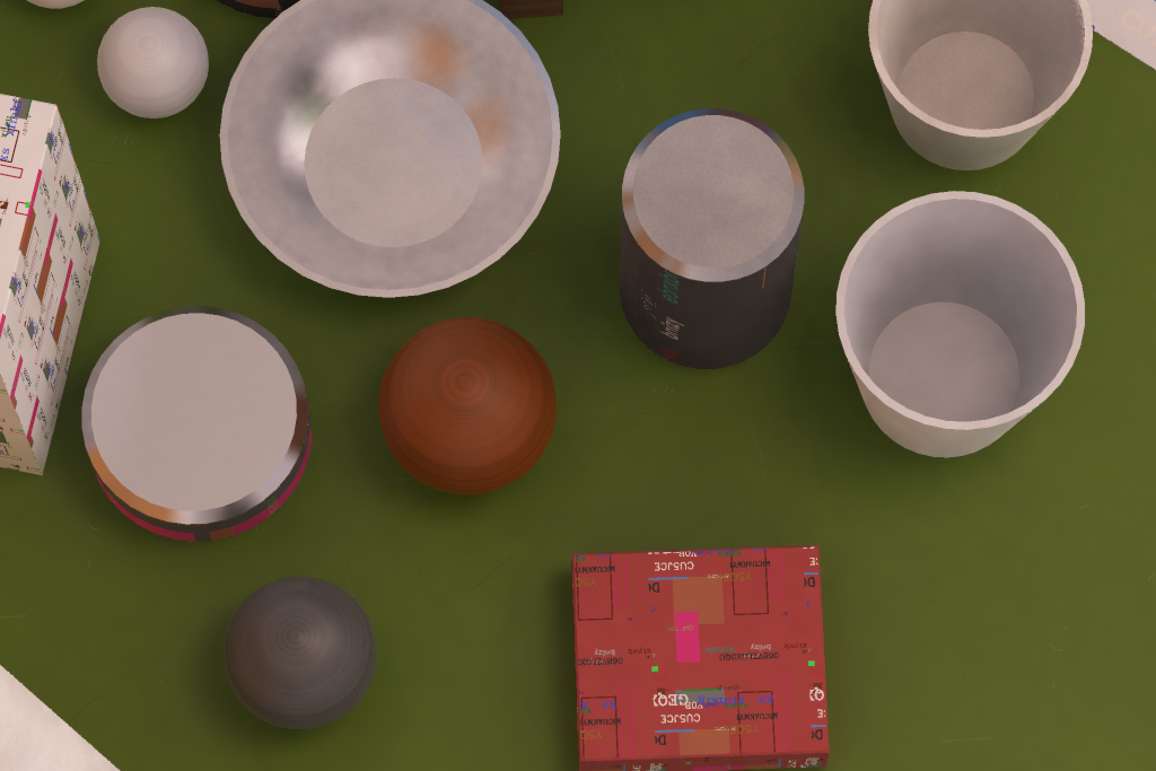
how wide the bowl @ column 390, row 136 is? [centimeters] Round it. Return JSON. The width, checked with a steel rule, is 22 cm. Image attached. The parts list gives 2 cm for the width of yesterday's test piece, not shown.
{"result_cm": 22}
